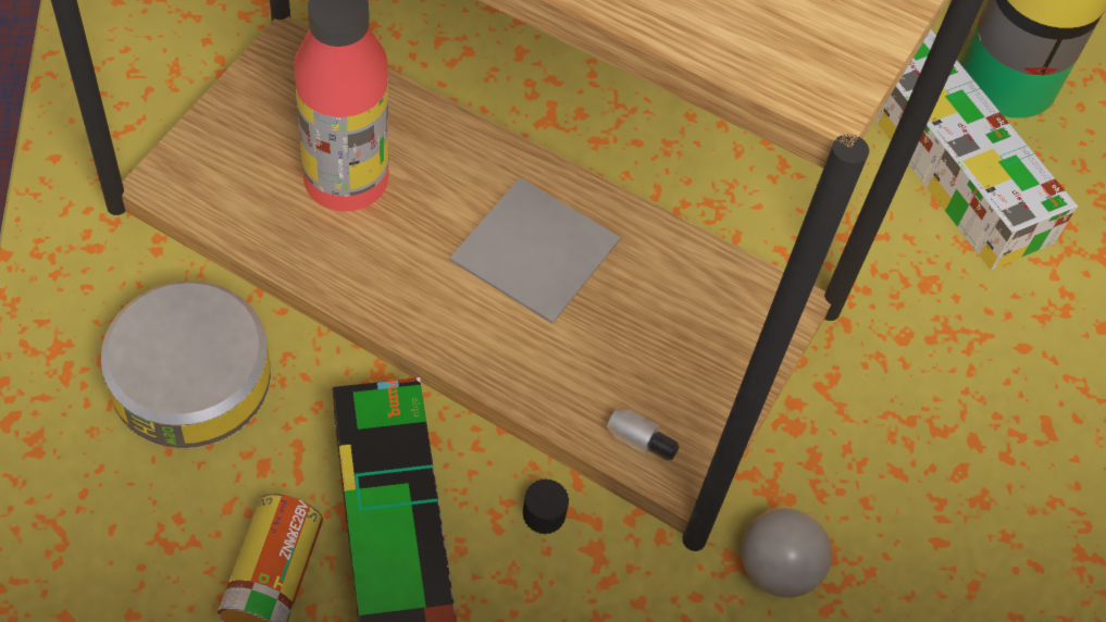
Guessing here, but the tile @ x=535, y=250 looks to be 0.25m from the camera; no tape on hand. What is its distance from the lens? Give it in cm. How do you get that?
True size ~ 6.7 cm
Edge pixels: (485, 217), (587, 281)
Size in the image = sqrt((587 - 485)**2 + (281 - 217)**2) = 120 px
Focal length ~ 1570 px
Depth = focal length * true size / size in the image = 1570 * 6.7 / 120 = 87.7 cm
